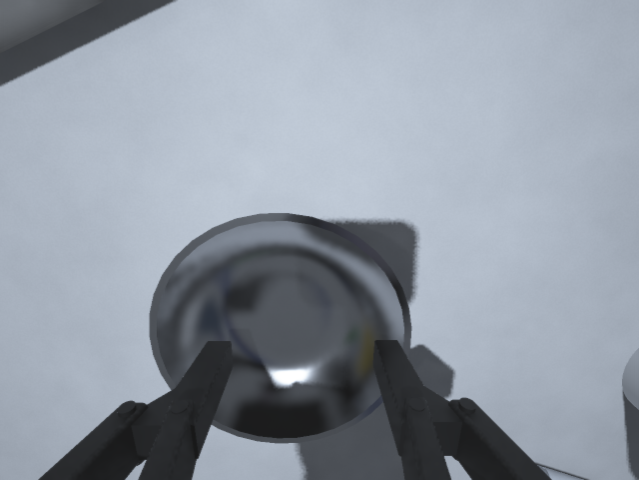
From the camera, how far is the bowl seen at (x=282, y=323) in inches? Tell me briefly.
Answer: The bowl seen at (x=282, y=323) sits about 5.7 in away.
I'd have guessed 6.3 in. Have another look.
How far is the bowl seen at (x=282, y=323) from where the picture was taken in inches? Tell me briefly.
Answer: Close to 5.7 in.
